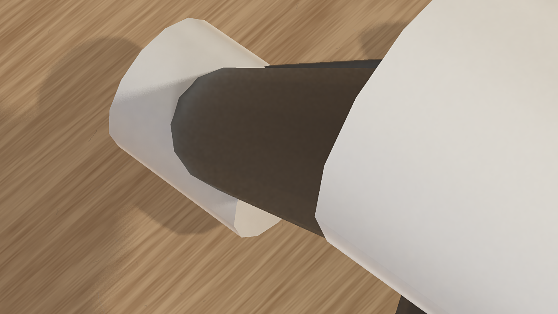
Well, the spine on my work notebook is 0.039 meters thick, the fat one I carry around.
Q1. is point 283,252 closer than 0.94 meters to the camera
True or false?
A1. True

